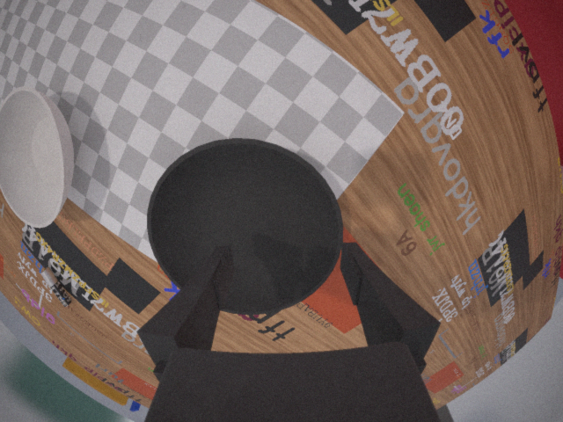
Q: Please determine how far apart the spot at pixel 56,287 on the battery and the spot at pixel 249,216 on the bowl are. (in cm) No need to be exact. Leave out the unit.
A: 25
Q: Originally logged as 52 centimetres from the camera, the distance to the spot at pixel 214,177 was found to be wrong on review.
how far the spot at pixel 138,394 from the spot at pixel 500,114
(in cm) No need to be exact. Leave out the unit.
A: 62
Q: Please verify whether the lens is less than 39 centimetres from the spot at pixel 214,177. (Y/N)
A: Y.
